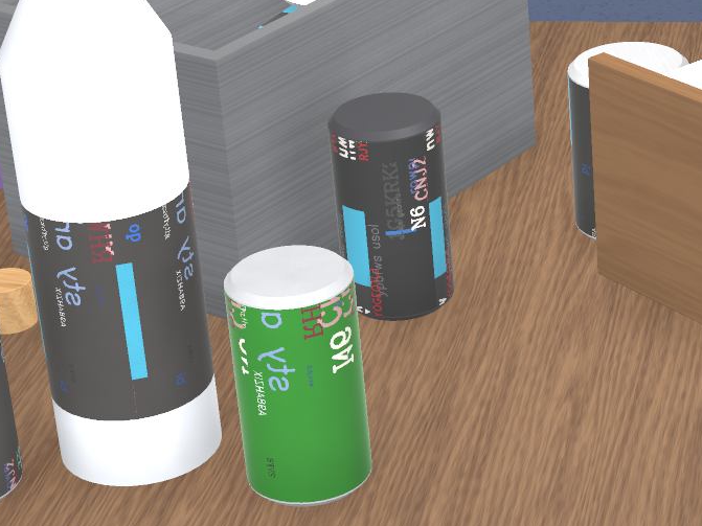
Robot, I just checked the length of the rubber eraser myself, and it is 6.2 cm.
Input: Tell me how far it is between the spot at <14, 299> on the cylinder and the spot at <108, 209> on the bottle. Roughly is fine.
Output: around 25 cm
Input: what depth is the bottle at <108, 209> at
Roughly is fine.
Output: around 120 cm
